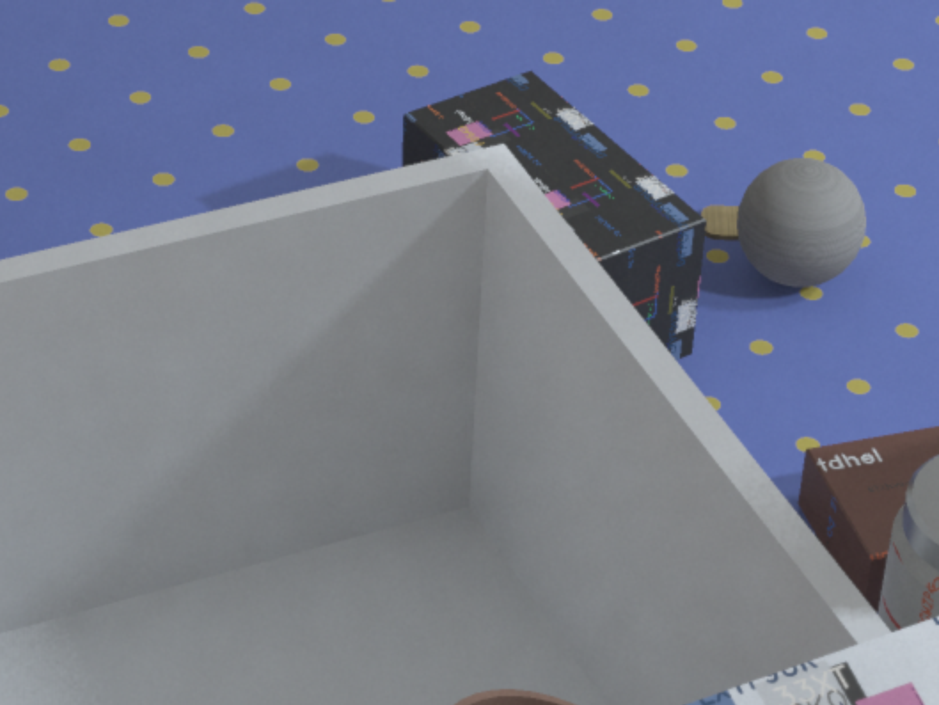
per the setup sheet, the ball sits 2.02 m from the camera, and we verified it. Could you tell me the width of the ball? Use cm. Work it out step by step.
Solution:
Distance from the camera = 202.0 cm (given)
Endpoints: (755, 267), (846, 177)
Apparent size = √((846 − 755)² + (267 − 177)²) = 128 px
Focal length ≈ 3330 px
Physical size = distance from the camera × apparent size ÷ focal length = 202.0 × 128 ÷ 3330 = 7.8 cm
